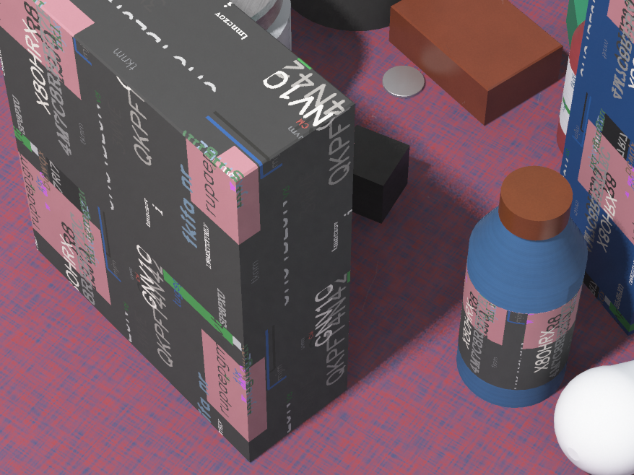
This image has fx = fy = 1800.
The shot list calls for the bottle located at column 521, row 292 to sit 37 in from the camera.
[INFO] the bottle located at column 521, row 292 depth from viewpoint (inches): 30
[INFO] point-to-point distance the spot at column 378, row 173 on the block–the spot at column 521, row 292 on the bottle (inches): 6
